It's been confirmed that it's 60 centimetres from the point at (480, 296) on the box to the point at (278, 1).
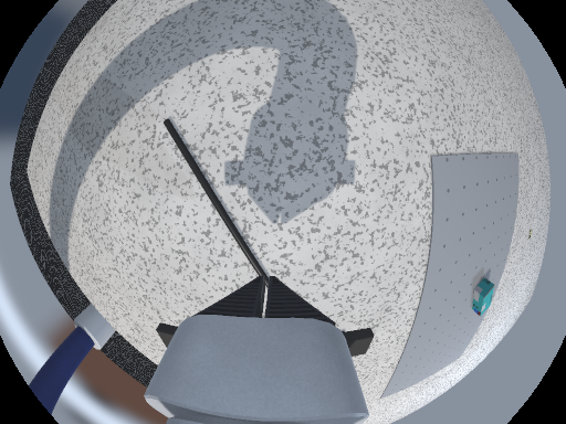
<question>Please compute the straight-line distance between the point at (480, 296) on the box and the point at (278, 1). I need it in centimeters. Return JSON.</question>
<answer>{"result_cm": 60}</answer>
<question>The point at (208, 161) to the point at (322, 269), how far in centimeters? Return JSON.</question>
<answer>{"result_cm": 17}</answer>
